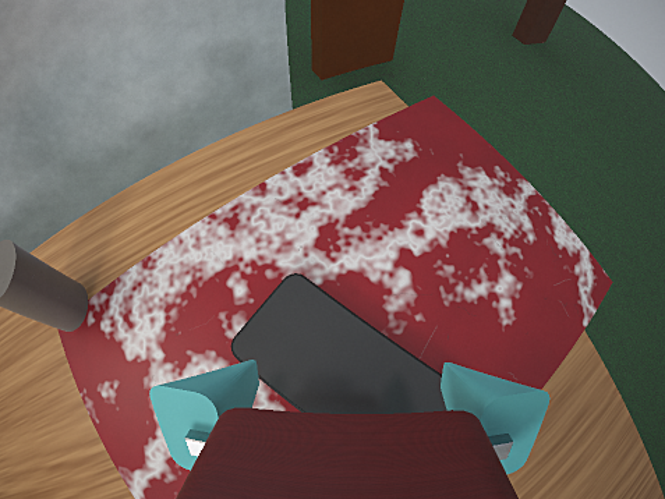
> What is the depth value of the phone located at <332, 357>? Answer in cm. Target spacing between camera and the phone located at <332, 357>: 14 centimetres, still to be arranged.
19.3
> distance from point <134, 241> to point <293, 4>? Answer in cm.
240.4
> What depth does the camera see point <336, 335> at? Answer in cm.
19.9
